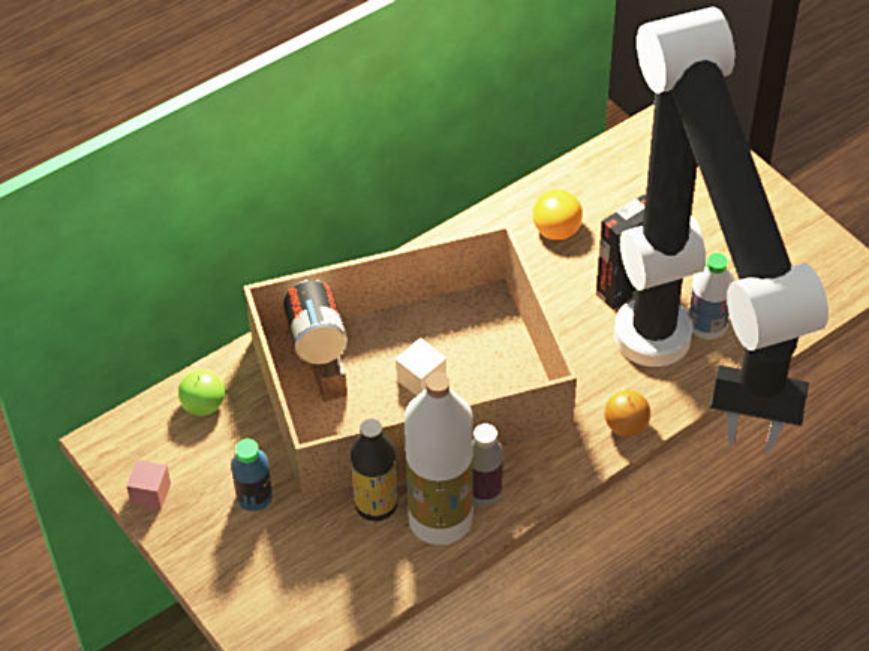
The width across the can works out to 0.2 feet.
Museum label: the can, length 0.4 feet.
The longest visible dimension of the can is 0.4 feet.
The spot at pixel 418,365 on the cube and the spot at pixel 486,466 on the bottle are 0.7 feet apart.
